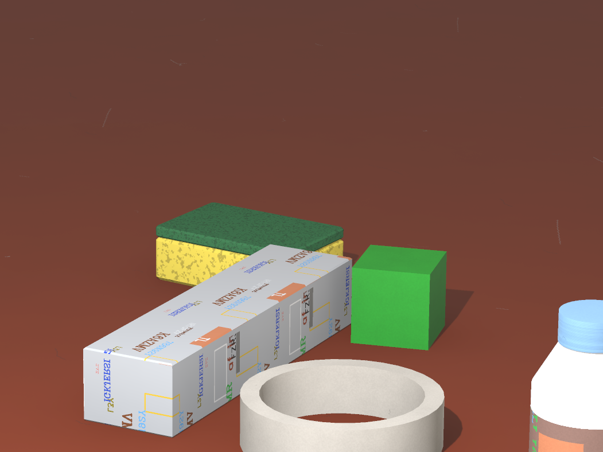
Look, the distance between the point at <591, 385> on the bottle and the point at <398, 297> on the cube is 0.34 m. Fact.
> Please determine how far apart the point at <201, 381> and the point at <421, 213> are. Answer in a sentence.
From the point at <201, 381> to the point at <421, 213> it is 0.43 m.
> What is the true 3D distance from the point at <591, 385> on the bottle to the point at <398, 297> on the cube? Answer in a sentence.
Between the point at <591, 385> on the bottle and the point at <398, 297> on the cube, the distance is 0.34 m.
